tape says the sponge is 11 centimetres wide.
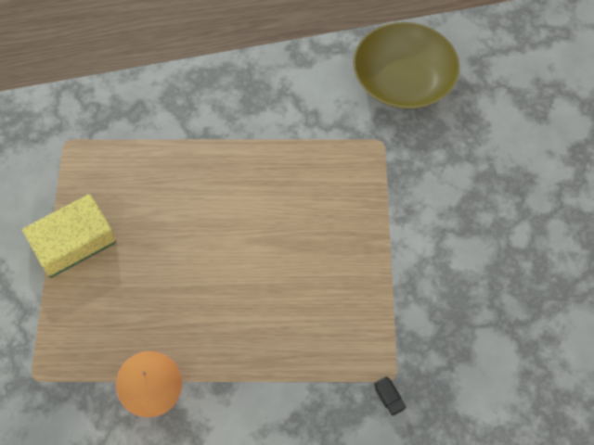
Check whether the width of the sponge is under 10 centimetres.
no

